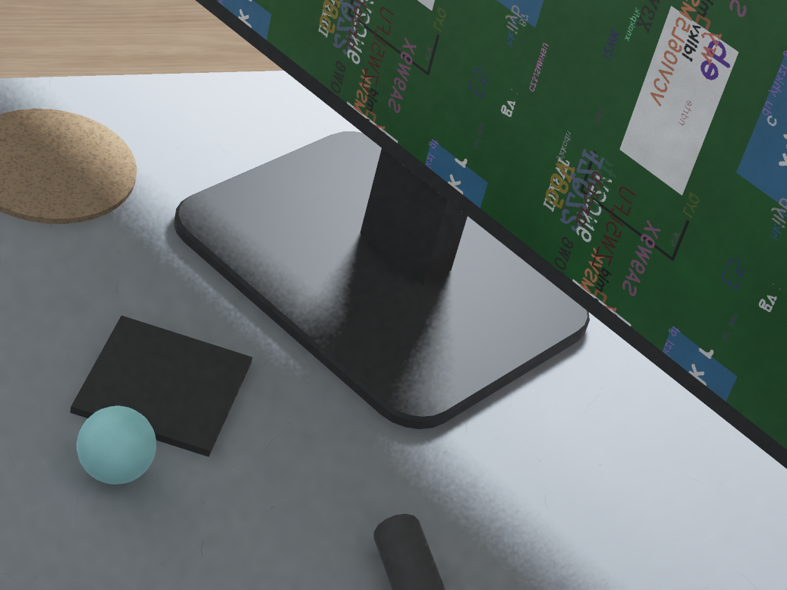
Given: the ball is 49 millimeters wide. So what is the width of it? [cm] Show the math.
Actual size: about 4.9 cm, as given
Answer: 4.9 cm
